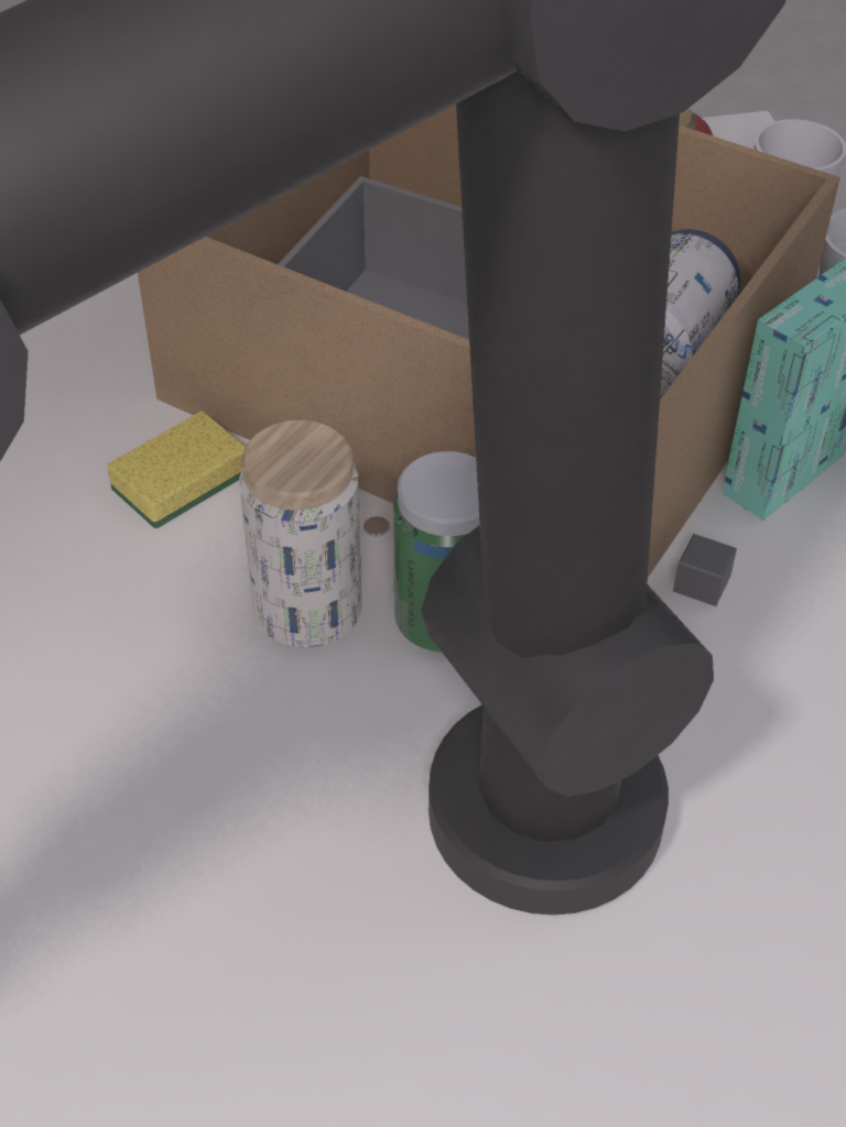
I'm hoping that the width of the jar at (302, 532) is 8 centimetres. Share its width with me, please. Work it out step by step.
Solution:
Distance from the camera ~ 99.8 cm
Edge pixels: (246, 536), (359, 530)
Span in pixels = sqrt((359 - 246)**2 + (536 - 530)**2) = 113 px
Focal length ~ 1600 px
Real span = distance from the camera * span in pixels / focal length = 99.8 * 113 / 1600 = 7.0 cm
